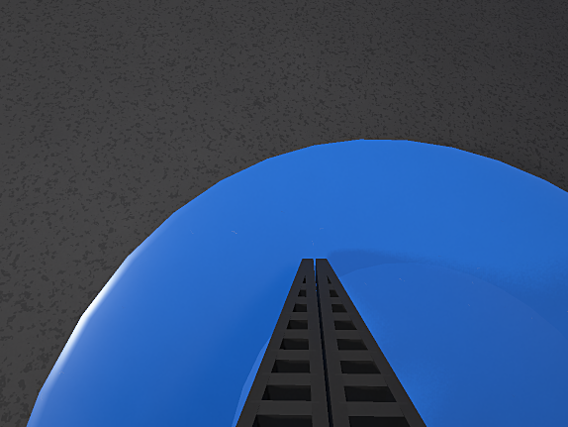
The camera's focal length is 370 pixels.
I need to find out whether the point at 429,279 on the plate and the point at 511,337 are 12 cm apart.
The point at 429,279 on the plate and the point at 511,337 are 3.6 cm apart.
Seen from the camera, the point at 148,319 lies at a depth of 11.7 cm.
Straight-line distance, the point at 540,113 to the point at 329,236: 16.6 cm.
